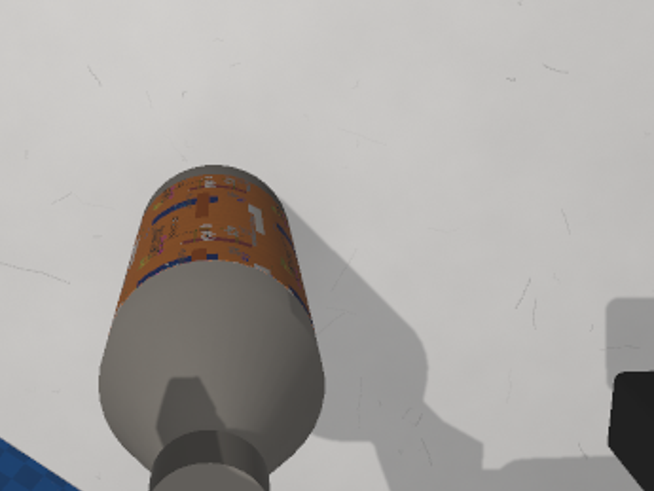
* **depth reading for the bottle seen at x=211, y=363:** 216 millimetres.
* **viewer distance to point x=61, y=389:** 383 millimetres.
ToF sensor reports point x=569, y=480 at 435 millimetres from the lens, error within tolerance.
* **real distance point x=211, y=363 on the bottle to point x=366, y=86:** 173 millimetres.
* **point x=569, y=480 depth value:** 435 millimetres.
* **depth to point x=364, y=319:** 389 millimetres.
